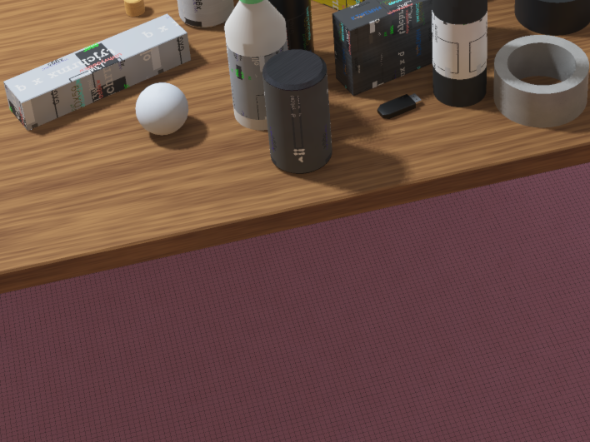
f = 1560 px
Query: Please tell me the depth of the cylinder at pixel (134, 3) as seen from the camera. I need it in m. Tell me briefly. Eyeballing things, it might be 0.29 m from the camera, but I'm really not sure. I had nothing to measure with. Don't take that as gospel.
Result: Relative to the camera, the cylinder at pixel (134, 3) sits at a depth of 1.87 m.
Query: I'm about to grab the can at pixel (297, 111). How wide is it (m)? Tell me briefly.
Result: The can at pixel (297, 111) measures 0.06 m across.
